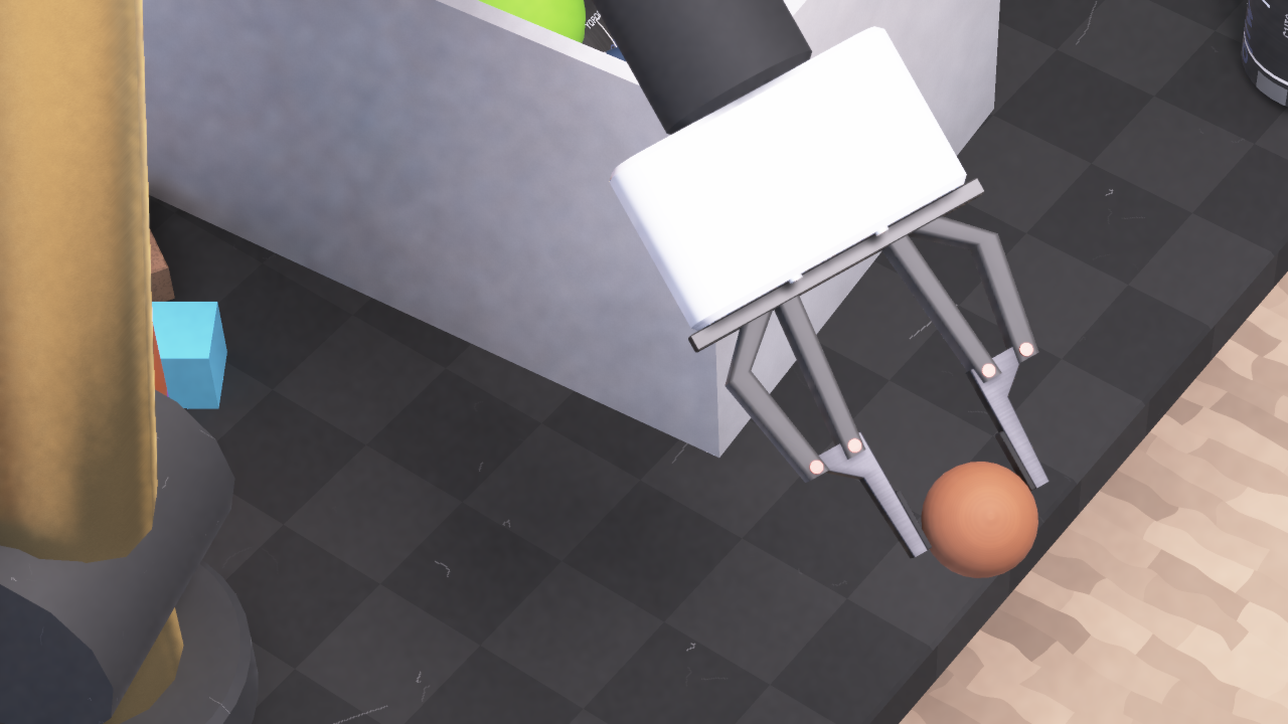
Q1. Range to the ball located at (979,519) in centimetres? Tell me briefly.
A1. Measured from the camera, the ball located at (979,519) is 116.5 cm away.

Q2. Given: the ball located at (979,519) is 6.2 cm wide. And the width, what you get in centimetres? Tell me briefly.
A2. The span of the ball located at (979,519) from edge to edge is 6.2 cm.

